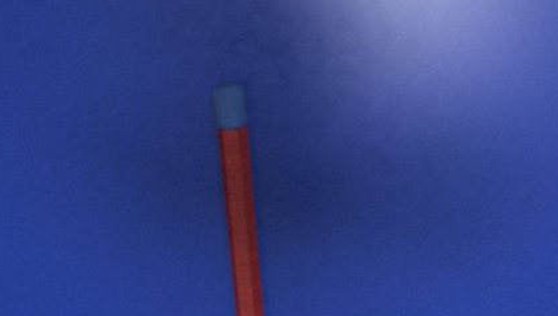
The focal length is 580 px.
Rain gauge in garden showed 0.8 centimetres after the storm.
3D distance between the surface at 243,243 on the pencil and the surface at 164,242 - 3.3 centimetres.
